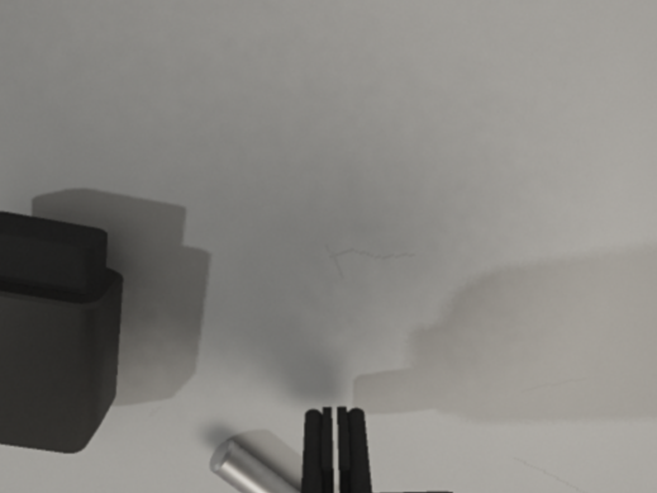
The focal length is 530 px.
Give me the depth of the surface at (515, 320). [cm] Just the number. 9.9
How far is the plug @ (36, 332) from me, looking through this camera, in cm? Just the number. 8.4
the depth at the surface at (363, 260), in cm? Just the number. 9.4
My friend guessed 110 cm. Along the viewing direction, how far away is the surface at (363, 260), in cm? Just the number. 9.4
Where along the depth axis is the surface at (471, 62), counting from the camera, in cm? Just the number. 8
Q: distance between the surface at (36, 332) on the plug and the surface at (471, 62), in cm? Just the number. 8
